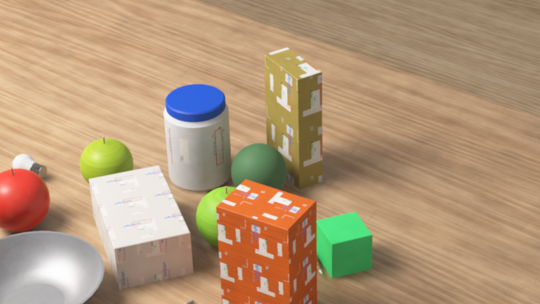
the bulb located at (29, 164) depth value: 1.7 metres
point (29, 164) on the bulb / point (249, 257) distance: 0.4 metres
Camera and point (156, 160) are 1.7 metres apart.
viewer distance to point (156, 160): 1.7 metres
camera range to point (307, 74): 1.5 metres
